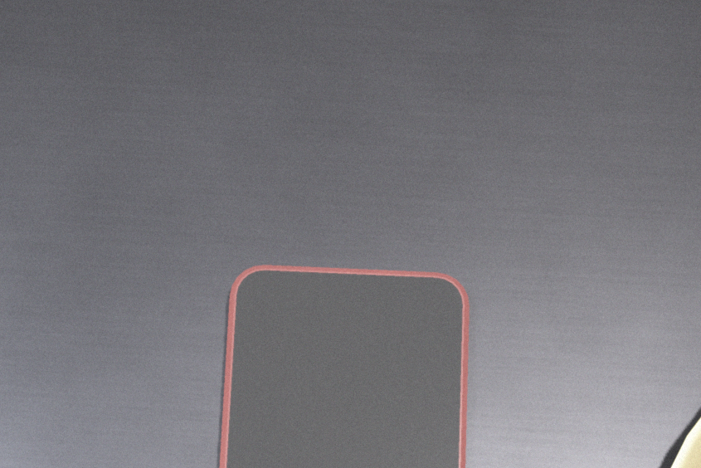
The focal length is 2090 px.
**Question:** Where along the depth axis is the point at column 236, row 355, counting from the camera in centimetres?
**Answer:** 59.4

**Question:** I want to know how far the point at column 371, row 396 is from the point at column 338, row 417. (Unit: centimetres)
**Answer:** 1.1

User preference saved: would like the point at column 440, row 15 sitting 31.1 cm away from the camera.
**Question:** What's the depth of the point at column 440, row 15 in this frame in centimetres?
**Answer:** 63.5

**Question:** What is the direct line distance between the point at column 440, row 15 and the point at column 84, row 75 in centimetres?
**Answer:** 10.9

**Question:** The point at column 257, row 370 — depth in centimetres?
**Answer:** 59.3

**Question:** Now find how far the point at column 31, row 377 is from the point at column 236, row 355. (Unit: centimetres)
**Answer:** 6

